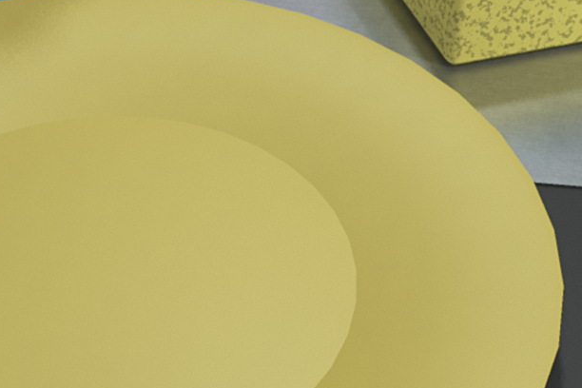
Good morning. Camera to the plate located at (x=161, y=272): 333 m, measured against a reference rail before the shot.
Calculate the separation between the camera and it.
It looks closer to 333 millimetres, so I'd double-check that 333 m.
